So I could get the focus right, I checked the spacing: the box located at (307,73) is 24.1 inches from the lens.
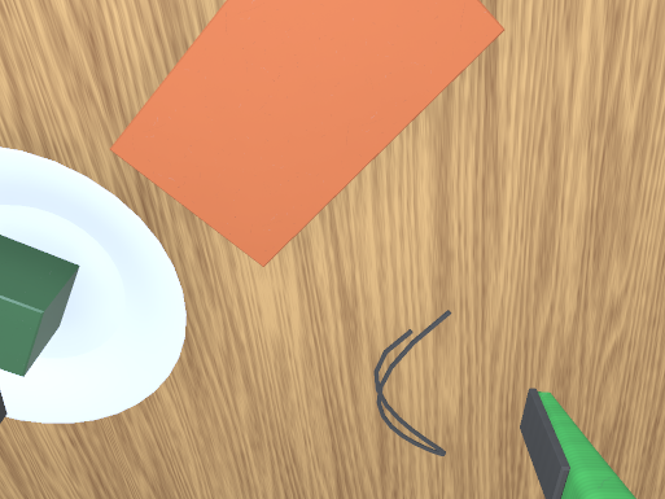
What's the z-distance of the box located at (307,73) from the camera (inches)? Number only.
24.1
